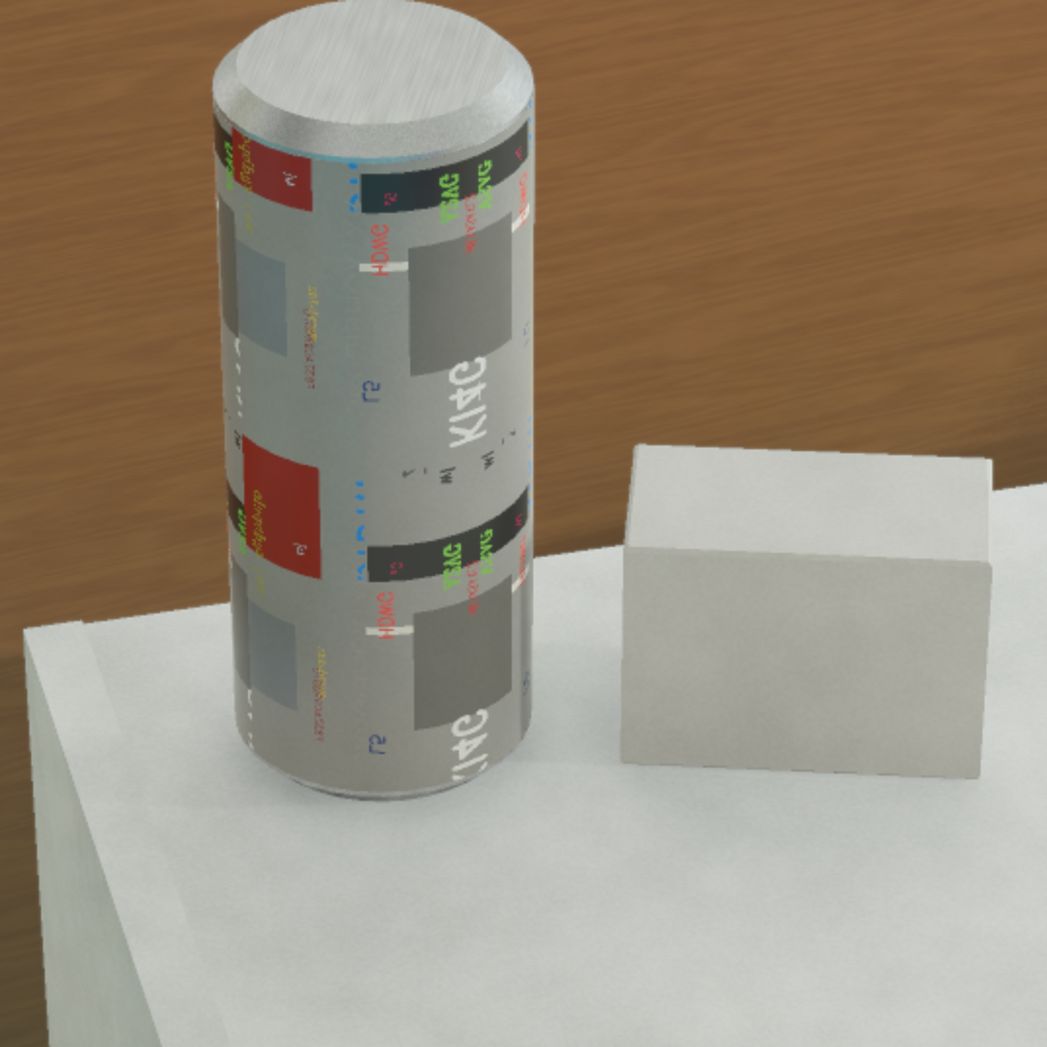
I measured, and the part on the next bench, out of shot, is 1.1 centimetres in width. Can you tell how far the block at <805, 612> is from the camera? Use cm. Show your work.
Real size ≈ 6.3 cm
Edges: (623, 604), (988, 619)
Size in pixels = √((988 - 623)² + (619 - 604)²) = 365 px
Focal length ≈ 4980 px
Distance = focal length × real size / size in pixels = 4980 × 6.3 / 365 = 86.0 cm
